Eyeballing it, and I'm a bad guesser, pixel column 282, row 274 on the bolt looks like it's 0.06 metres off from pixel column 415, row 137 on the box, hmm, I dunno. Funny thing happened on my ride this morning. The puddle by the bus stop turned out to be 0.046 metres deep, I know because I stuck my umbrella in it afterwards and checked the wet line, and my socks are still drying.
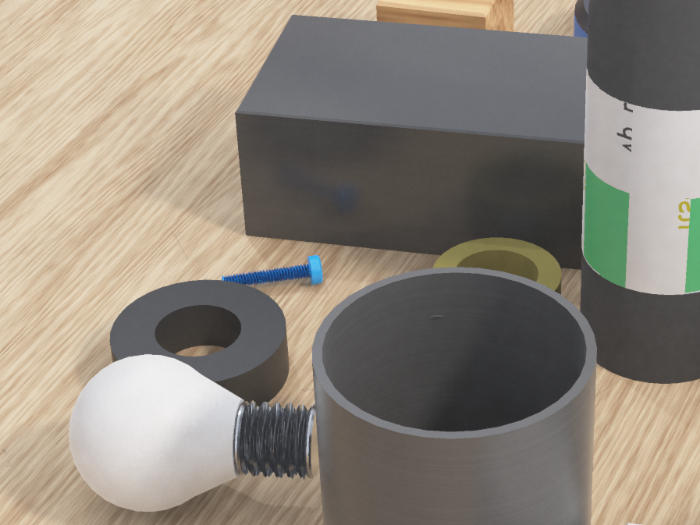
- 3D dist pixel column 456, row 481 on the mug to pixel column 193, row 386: 0.14 metres.
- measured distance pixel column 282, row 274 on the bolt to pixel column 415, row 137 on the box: 0.08 metres.
